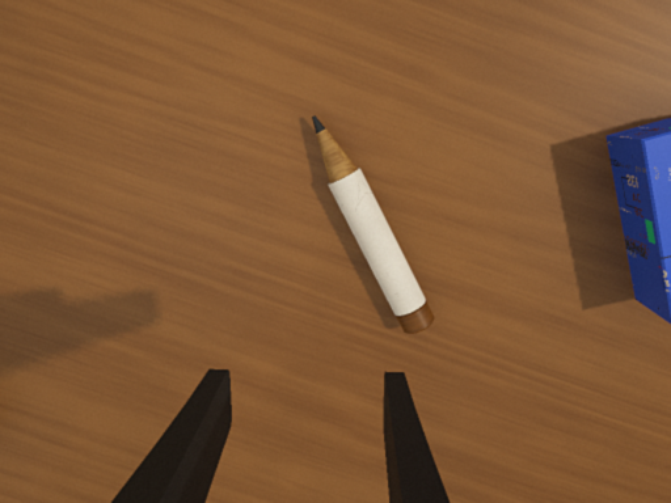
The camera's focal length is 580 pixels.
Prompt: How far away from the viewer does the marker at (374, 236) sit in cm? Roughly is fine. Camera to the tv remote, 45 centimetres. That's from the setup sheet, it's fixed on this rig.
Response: Around 24 centimetres

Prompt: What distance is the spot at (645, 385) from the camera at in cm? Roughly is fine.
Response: Around 27 centimetres

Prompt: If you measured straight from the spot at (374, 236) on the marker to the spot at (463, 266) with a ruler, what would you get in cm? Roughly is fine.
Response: Around 5 centimetres

